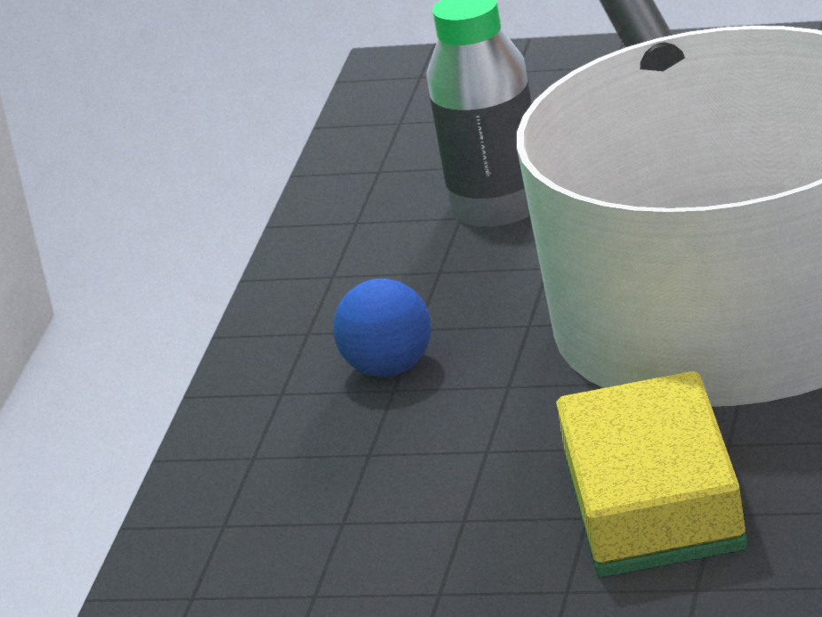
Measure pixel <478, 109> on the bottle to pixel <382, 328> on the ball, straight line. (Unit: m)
0.15 meters.

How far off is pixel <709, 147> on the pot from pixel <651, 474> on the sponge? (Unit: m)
0.26 meters.

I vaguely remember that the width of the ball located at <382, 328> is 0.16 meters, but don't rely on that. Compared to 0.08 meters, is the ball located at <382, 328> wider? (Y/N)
N.

